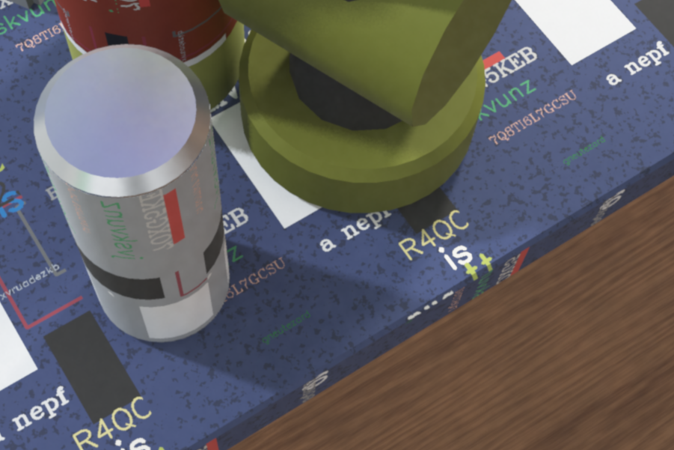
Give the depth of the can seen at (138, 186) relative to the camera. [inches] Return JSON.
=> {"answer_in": 12.8}
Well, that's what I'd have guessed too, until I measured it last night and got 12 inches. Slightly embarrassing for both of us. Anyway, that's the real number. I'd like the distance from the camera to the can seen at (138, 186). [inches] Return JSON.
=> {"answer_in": 12}
